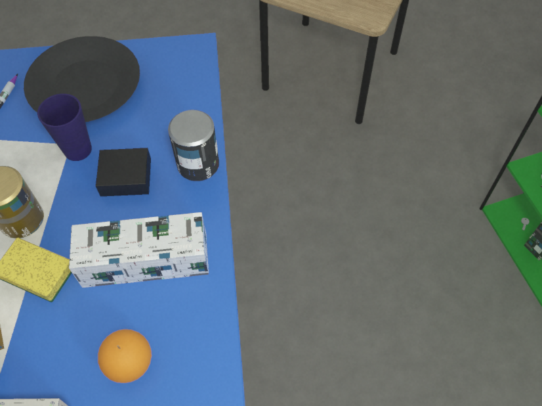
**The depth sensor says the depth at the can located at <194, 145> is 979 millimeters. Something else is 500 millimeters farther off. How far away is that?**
1479 millimeters.

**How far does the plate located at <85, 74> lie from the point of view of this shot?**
1194 millimeters.

